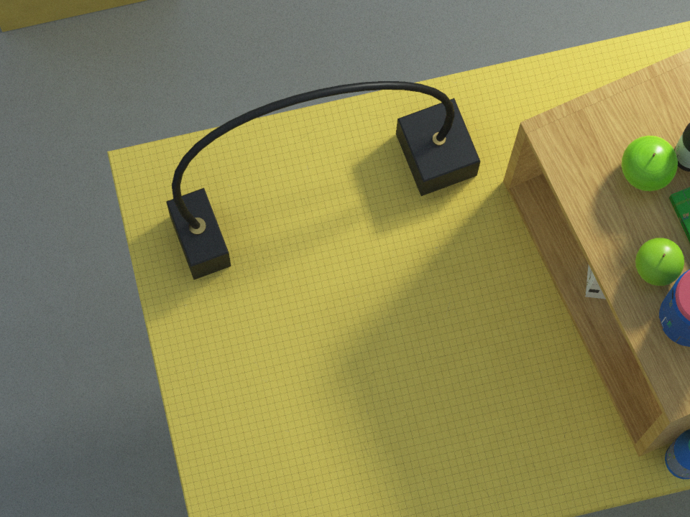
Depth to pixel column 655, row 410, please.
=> 3.03m.
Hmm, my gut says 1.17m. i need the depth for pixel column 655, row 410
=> 3.03m.
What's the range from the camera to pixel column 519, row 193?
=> 3.1m.
